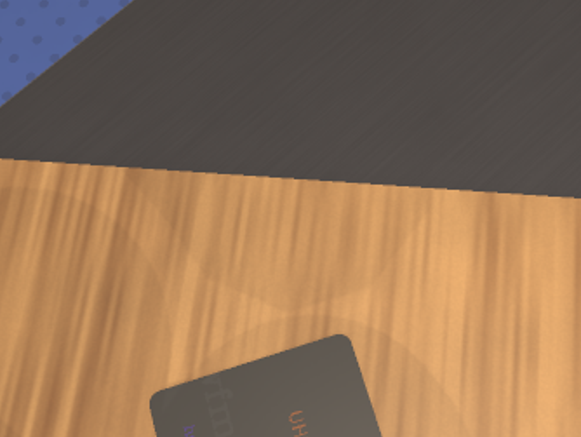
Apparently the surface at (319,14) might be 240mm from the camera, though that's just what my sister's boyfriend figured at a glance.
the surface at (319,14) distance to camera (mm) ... 245
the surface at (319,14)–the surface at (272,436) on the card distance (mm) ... 124
